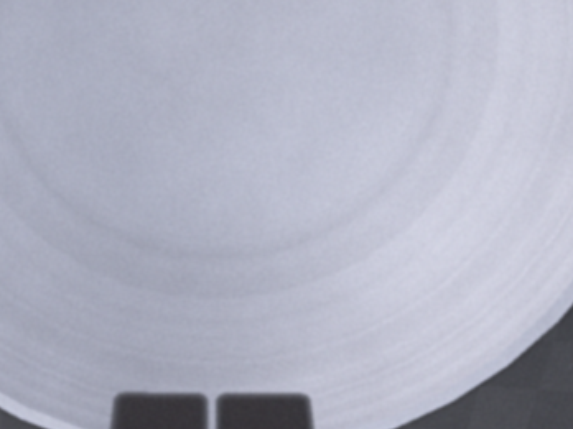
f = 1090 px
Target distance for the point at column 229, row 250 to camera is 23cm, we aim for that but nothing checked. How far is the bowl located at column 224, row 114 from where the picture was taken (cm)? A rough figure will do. 21cm
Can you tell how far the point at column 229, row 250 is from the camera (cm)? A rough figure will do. 22cm
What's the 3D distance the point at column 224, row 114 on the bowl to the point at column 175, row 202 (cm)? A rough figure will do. 2cm
